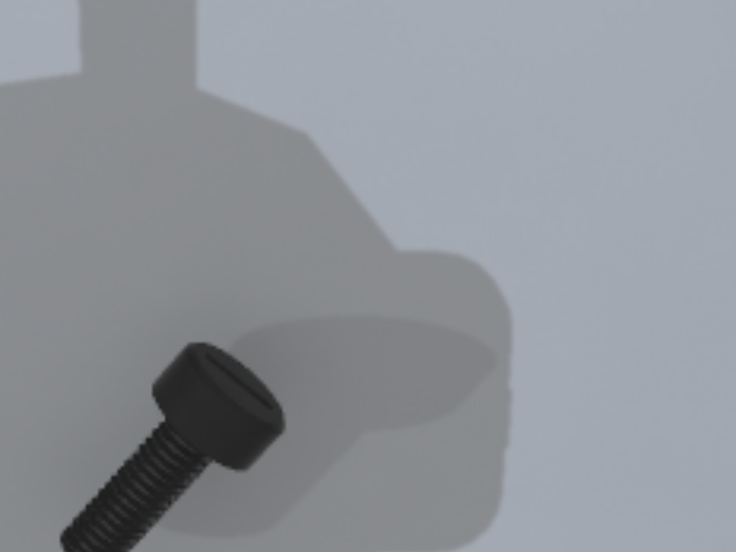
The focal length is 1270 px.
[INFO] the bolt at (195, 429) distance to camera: 17.5 centimeters.
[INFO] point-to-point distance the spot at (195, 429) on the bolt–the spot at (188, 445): 0.6 centimeters.
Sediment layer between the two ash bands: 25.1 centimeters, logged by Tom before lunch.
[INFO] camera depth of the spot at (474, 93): 18.5 centimeters.
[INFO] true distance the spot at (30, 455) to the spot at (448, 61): 8.7 centimeters.
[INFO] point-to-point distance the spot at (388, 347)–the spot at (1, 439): 6.2 centimeters.
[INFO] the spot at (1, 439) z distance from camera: 19.4 centimeters.
